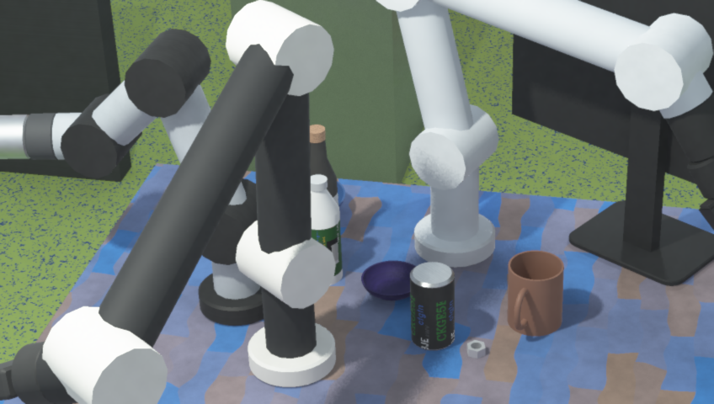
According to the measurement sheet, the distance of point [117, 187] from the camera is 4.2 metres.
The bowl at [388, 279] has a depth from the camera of 2.51 metres.
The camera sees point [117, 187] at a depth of 4.2 metres.
